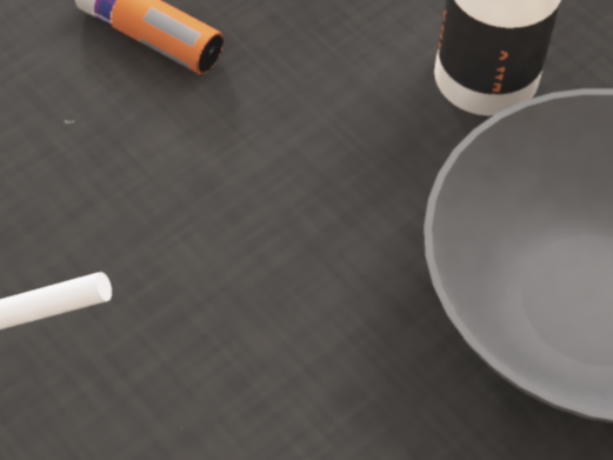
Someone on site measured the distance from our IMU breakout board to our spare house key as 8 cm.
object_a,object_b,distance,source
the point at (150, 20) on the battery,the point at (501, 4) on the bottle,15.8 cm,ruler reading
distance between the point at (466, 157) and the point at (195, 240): 11.7 cm
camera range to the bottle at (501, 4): 54.8 cm
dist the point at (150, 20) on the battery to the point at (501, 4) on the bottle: 15.8 cm
